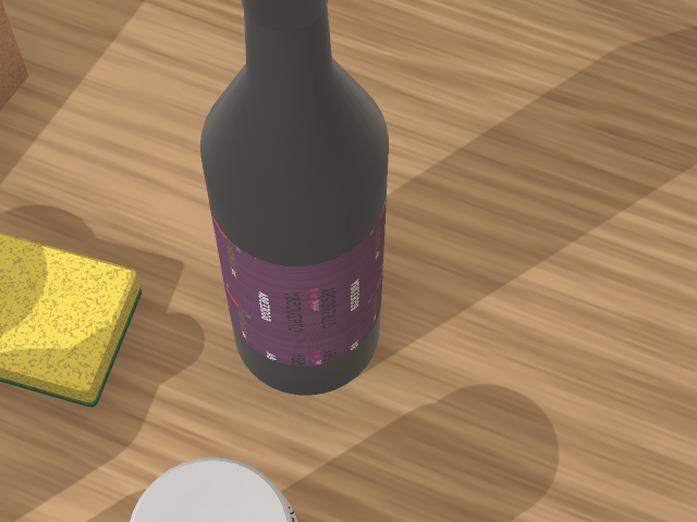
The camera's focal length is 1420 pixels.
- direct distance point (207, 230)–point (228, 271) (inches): 5.4
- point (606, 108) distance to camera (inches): 31.4
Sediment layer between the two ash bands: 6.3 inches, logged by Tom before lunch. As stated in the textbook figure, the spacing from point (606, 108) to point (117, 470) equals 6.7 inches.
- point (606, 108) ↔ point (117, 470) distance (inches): 6.7
